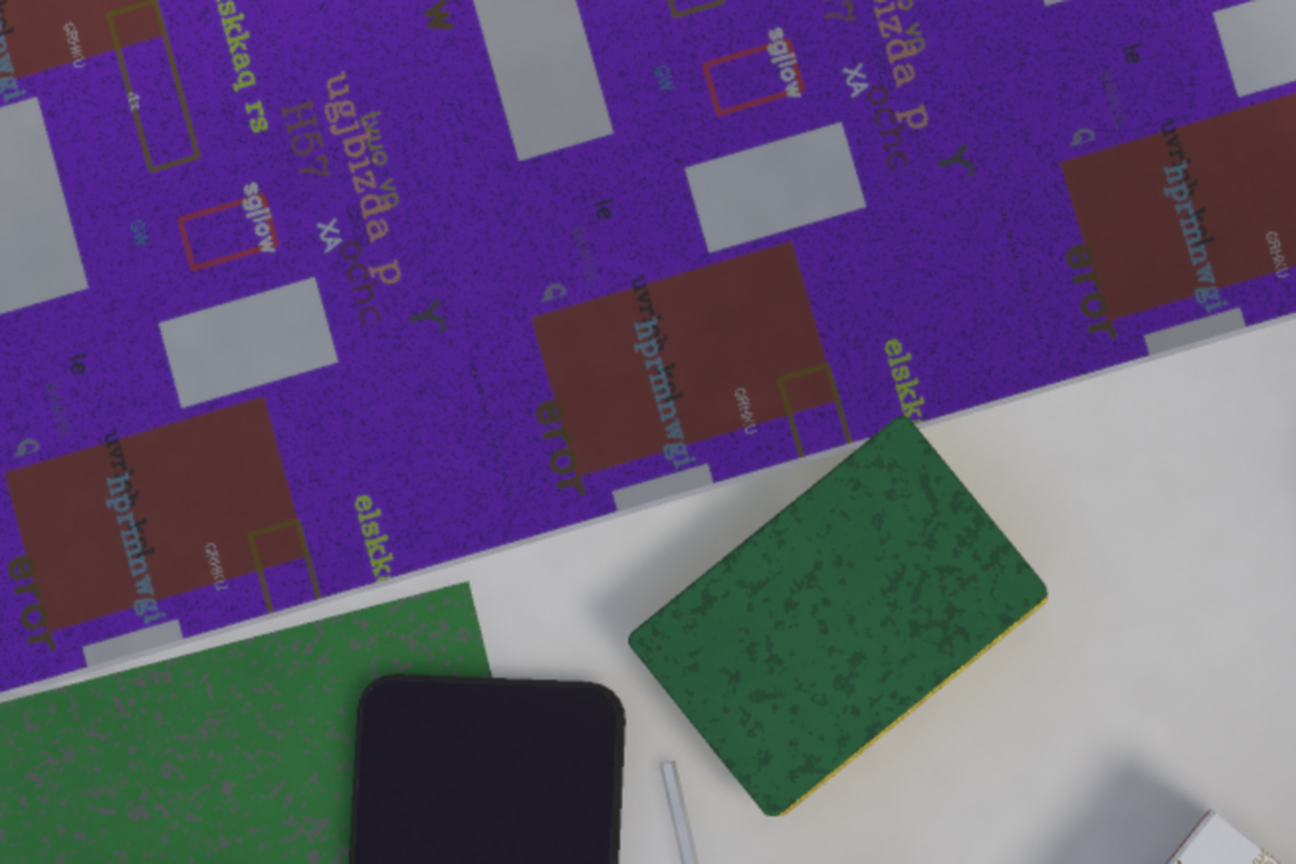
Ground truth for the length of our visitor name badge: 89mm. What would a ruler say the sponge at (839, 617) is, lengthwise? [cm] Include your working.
Distance ≈ 96.2 cm
Edges: (697, 732), (979, 503)
Size in the image = √((979 − 697)² + (732 − 503)²) = 363 px
Focal length ≈ 3400 px
True size = distance × size in the image ÷ focal length = 96.2 × 363 ÷ 3400 = 10.3 cm
